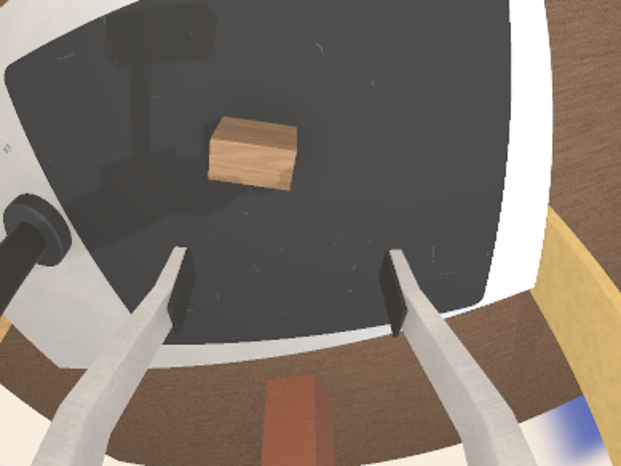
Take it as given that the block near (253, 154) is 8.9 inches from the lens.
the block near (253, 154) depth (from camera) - 8.9 inches
